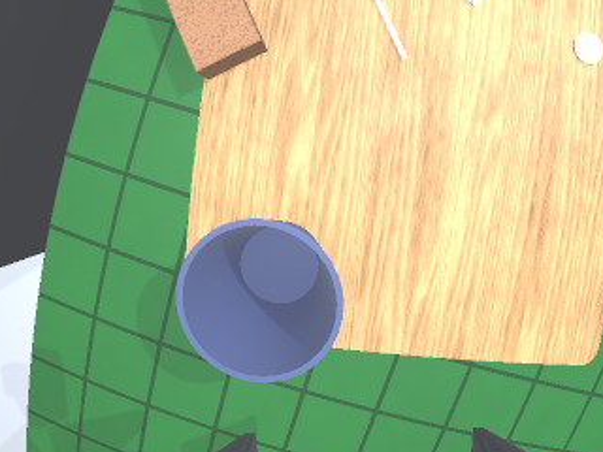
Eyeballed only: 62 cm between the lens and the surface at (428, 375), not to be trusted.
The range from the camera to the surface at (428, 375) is 30 cm.
